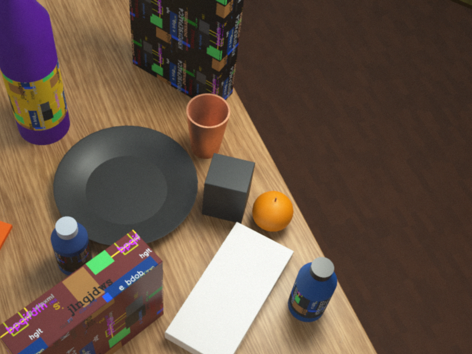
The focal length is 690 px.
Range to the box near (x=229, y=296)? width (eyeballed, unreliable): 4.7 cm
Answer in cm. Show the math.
Real size: about 9.8 cm
Edge pixels: (200, 277), (259, 312)
Apparent size = sqrt((259 - 200)^2 + (312 - 277)^2) = 69 px
Distance = focal length * real size / apparent size = 690 * 9.8 / 69 = 98.0 cm
